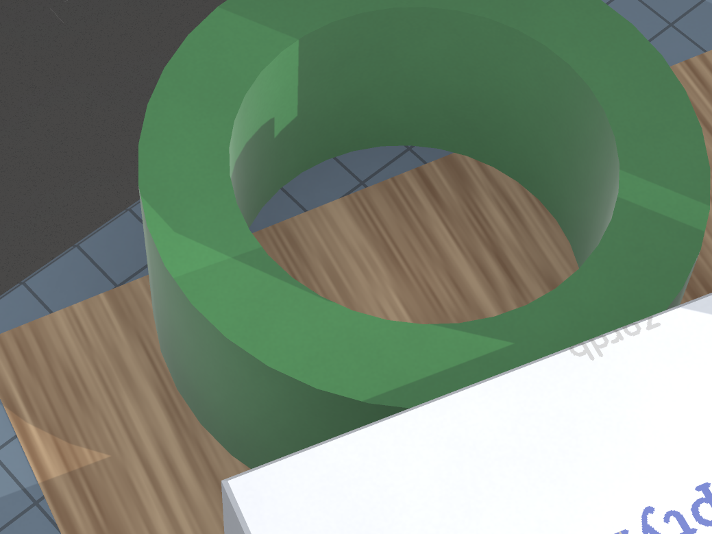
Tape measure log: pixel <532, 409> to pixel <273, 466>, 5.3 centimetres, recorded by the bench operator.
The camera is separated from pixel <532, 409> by 34.8 centimetres.
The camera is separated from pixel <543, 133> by 46.3 centimetres.
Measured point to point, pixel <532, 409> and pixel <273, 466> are 5.3 centimetres apart.
